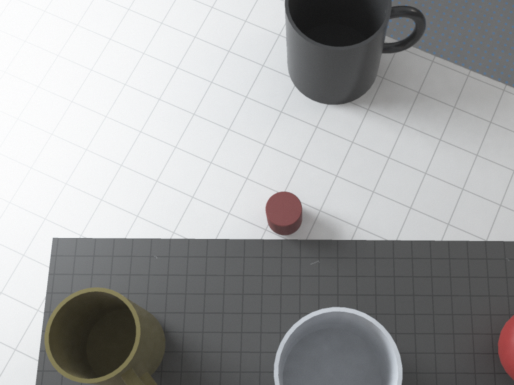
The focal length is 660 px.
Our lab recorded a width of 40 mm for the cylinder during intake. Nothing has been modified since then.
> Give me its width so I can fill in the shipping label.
40 mm
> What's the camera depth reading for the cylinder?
721 mm
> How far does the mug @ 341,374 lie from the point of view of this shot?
707 mm
